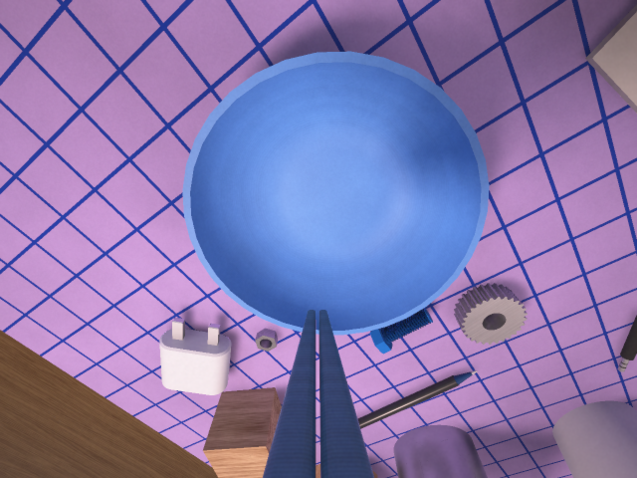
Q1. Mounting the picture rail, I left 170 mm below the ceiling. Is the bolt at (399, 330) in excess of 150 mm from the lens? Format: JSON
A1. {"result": true}

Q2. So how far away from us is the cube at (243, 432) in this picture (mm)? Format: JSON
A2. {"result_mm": 207}

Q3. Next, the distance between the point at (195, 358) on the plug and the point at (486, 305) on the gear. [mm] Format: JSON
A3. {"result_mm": 177}

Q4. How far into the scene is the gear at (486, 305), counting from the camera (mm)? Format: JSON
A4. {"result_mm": 176}

